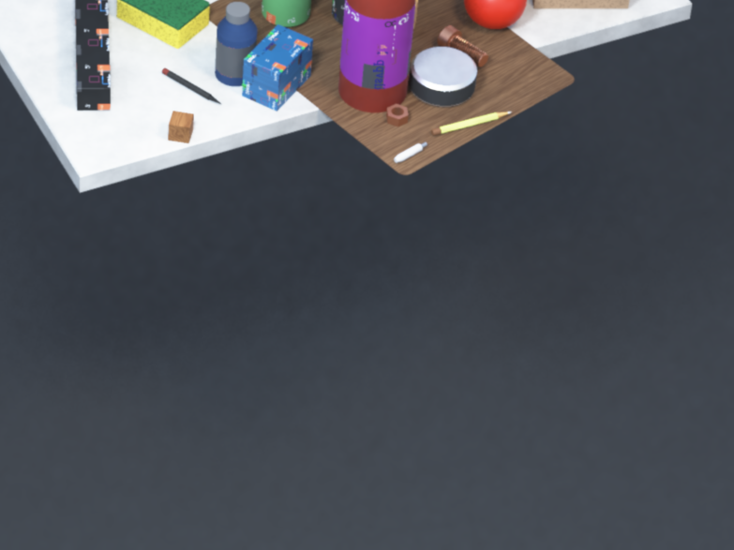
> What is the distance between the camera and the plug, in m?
4.08
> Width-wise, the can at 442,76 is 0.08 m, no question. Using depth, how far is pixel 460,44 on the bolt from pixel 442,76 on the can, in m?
0.08
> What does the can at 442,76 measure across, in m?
0.08
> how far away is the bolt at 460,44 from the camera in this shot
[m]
3.99
